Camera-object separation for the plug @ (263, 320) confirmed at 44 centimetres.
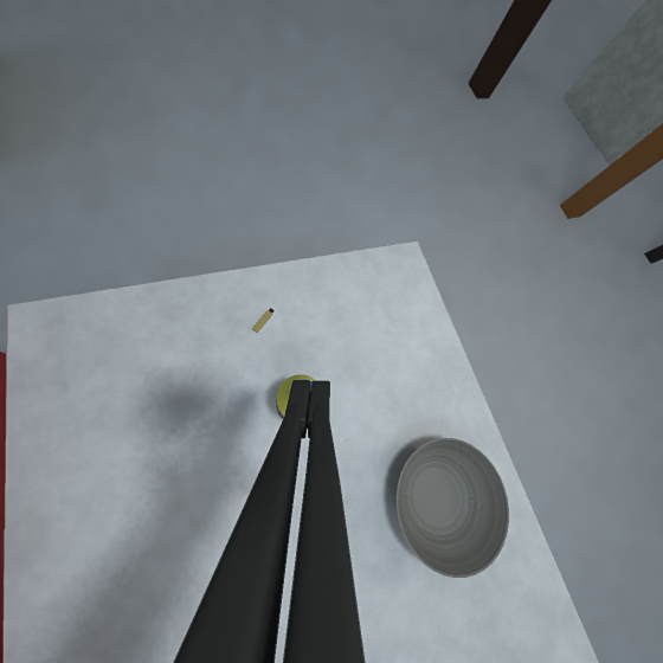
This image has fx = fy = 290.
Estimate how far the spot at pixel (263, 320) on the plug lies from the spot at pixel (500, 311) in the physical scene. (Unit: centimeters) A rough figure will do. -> approximately 127 centimetres
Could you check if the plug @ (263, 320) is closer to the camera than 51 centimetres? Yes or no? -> yes
